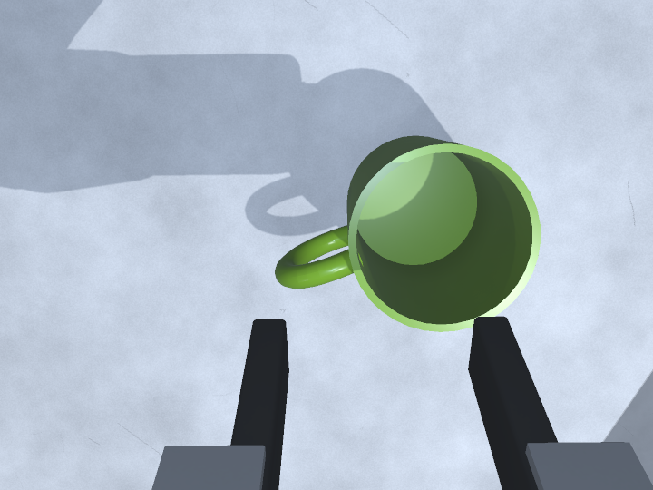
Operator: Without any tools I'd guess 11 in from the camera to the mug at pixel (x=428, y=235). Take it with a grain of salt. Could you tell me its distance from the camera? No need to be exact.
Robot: Around 13 in.
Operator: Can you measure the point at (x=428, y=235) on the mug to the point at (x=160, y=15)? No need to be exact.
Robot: Roughly 7 in.
